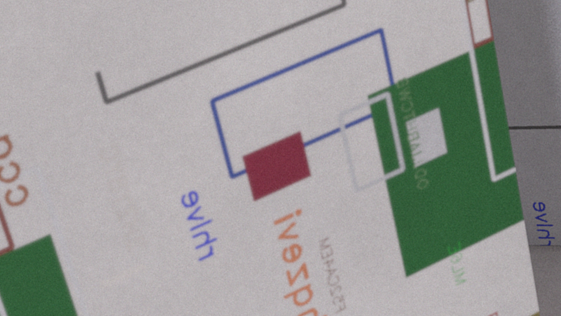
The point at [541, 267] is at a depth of 397 mm.
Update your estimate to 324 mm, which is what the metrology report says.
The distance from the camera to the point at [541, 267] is 324 mm.
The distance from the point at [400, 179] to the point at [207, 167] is 26 mm.
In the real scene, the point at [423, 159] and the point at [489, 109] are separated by 11 mm, point to point.
